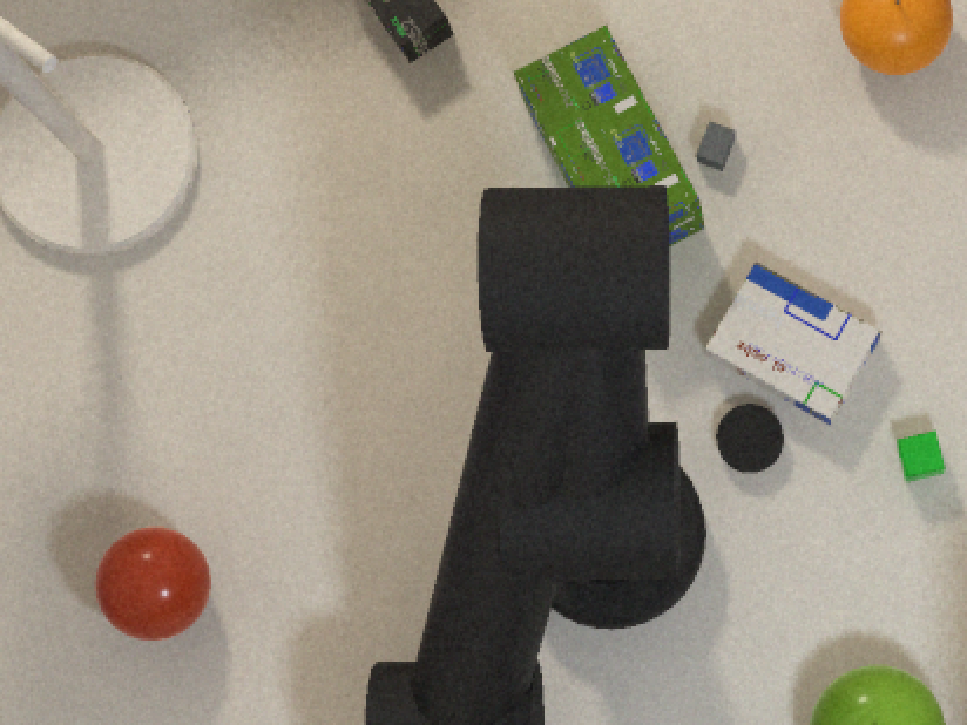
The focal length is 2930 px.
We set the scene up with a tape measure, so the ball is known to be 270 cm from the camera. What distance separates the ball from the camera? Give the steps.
Distance = 270.0 cm (given)
No estimate is needed, so the answer is 270.0 cm.
